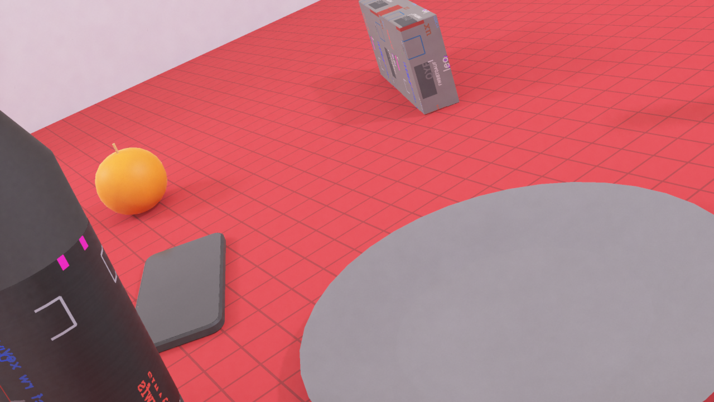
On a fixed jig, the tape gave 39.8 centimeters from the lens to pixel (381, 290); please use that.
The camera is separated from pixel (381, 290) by 39.8 centimeters.
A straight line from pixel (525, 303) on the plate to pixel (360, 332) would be 7.9 centimeters long.
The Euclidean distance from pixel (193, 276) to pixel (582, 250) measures 23.4 centimeters.
